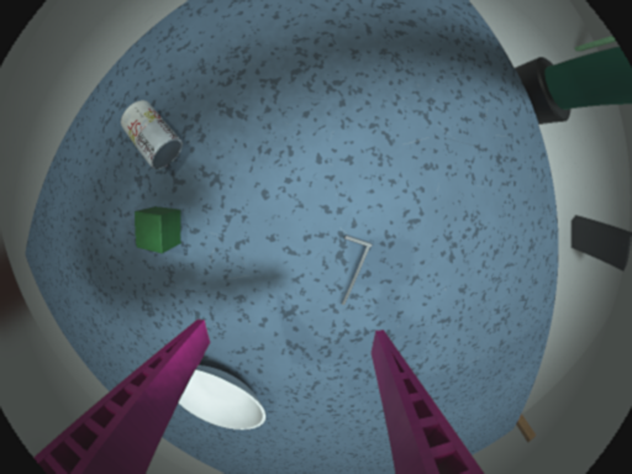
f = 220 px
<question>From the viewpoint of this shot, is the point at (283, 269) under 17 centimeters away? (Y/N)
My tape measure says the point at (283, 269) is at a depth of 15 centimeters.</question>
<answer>Y.</answer>
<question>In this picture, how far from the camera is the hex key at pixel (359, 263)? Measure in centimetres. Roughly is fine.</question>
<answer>Approx. 15 centimeters.</answer>
